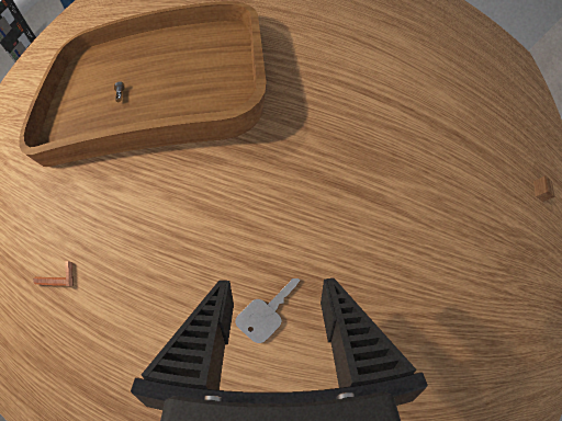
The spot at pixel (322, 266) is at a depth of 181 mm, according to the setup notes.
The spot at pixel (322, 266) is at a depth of 181 mm.
